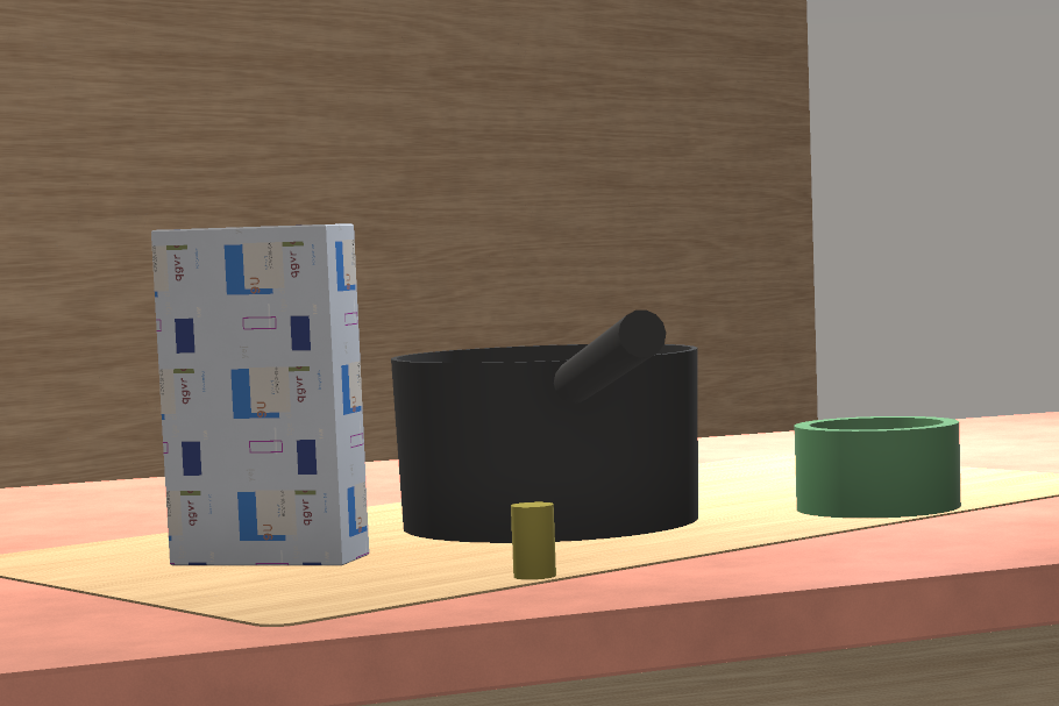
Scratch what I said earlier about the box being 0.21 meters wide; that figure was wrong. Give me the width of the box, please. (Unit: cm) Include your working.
Distance ≈ 115.1 cm
Endpoints: (161, 402), (361, 392)
Apparent size = √((361 - 161)² + (402 - 392)²) = 200 px
Focal length ≈ 2290 px
True size = distance · apparent size / focal length = 115.1 · 200 / 2290 = 10.1 cm
